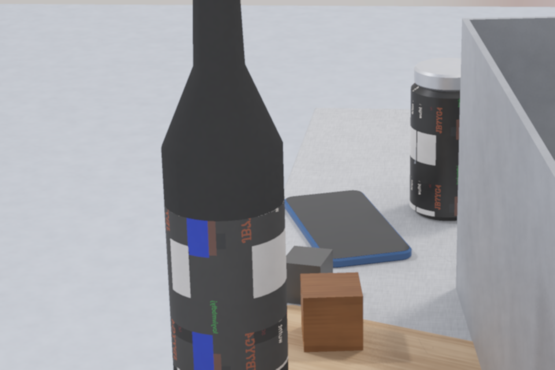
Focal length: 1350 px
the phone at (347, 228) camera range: 1186 mm.
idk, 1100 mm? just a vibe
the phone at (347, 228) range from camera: 1186 mm.
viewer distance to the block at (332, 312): 966 mm.
